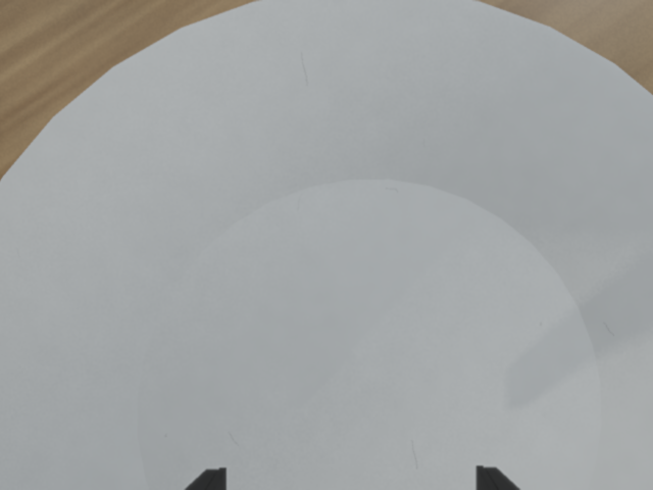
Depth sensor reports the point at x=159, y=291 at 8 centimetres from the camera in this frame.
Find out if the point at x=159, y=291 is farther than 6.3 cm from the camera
Yep
